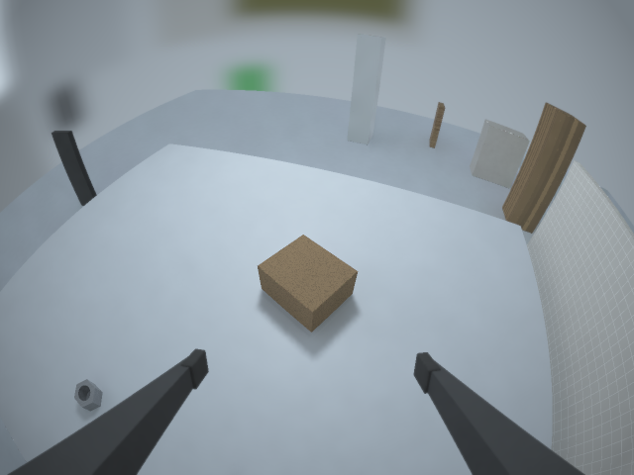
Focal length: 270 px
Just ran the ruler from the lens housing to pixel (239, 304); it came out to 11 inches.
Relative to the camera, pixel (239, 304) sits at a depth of 11 inches.
